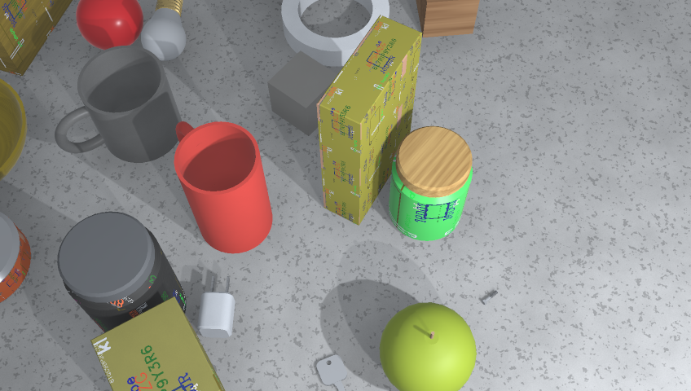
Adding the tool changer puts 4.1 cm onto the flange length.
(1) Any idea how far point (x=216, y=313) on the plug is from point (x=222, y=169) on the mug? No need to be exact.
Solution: The distance is about 13 cm.
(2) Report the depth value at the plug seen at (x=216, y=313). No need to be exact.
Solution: Somewhere near 62 cm.
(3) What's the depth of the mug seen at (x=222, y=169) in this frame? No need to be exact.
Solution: I'd estimate 66 cm.
